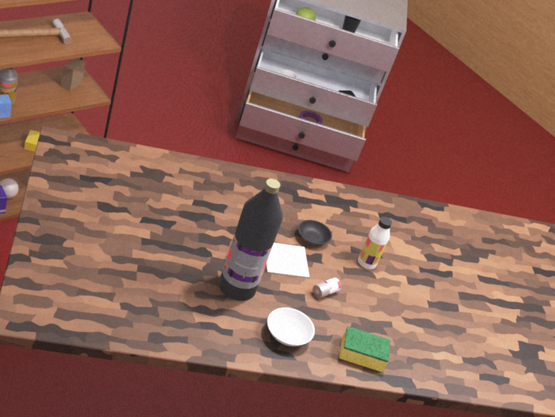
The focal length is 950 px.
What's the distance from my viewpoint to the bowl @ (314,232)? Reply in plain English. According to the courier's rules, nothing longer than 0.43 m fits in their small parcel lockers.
The z-distance from the camera to the bowl @ (314,232) is 2.39 m.
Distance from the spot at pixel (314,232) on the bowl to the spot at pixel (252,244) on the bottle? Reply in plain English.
Measured in 3D, the distance from the spot at pixel (252,244) on the bottle to the spot at pixel (314,232) on the bowl is 0.39 m.
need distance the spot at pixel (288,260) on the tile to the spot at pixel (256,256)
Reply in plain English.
In the real scene, the spot at pixel (288,260) on the tile and the spot at pixel (256,256) are separated by 0.24 m, point to point.
